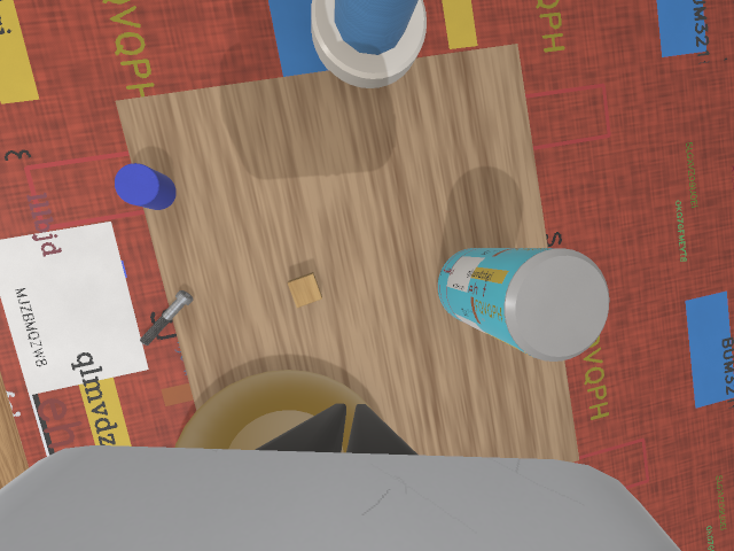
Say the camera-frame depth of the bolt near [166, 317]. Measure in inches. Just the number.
11
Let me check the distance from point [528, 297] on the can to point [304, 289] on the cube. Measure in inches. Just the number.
6
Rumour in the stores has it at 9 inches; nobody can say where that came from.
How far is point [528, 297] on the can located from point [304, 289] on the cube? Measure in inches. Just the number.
6
